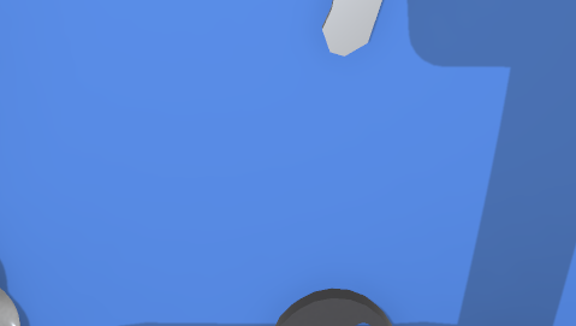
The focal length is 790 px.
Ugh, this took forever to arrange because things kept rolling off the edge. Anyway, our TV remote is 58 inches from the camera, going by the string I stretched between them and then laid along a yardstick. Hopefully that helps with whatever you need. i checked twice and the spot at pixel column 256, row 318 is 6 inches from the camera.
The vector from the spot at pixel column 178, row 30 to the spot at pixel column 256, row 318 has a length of 2 inches.
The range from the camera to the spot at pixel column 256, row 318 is 6 inches.
